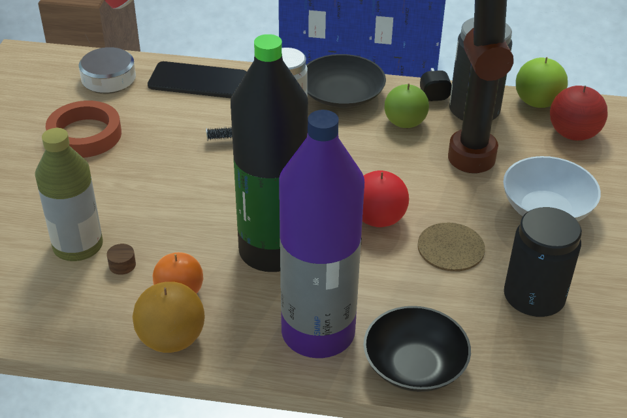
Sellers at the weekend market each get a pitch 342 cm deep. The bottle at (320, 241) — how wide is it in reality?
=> 8 cm
